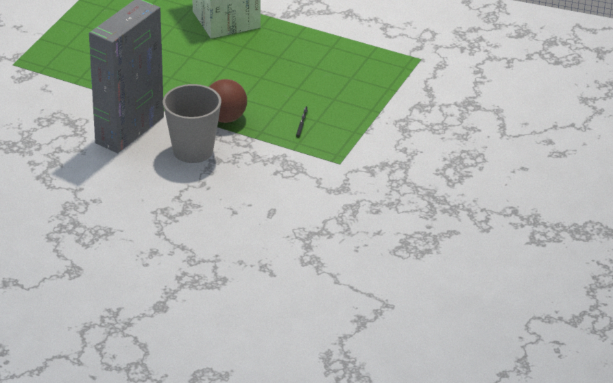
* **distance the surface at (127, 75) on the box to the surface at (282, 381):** 1.6 feet.
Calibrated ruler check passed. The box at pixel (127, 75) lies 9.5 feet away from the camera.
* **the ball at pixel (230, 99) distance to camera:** 9.7 feet.
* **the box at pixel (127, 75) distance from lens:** 9.5 feet.
